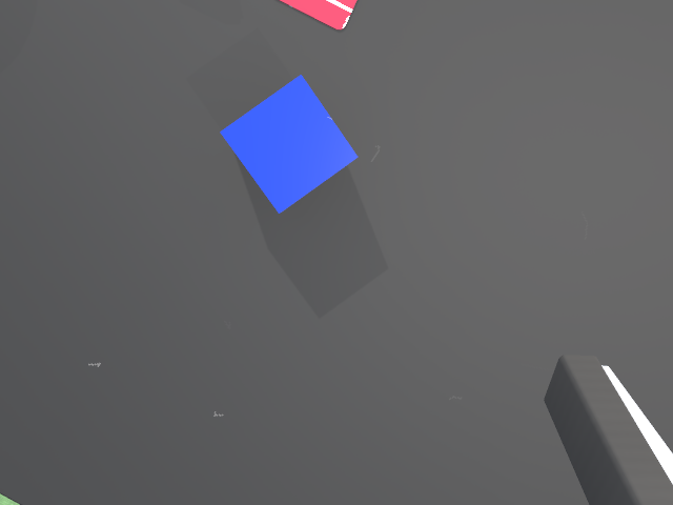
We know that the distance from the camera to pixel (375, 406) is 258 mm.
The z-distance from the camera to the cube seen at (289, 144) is 205 mm.
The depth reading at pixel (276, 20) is 238 mm.
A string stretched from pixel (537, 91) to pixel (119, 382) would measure 246 mm.
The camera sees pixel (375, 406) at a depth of 258 mm.
